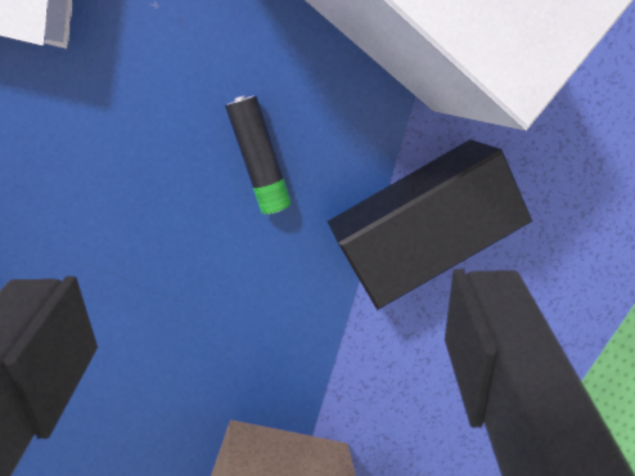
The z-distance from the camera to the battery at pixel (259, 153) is 8.7 inches.
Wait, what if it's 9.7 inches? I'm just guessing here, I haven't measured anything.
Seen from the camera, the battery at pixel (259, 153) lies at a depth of 8.7 inches.
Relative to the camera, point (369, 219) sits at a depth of 8.7 inches.
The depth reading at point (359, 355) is 10.8 inches.
